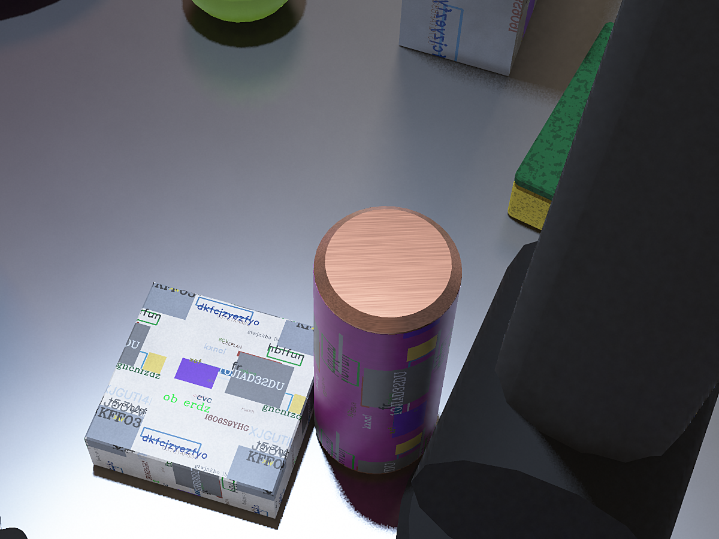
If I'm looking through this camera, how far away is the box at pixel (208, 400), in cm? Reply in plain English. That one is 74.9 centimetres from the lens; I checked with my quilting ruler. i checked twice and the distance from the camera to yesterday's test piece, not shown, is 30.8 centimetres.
74.9 centimetres from the camera.
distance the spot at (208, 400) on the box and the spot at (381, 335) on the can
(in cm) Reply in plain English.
I get 16.1 centimetres.
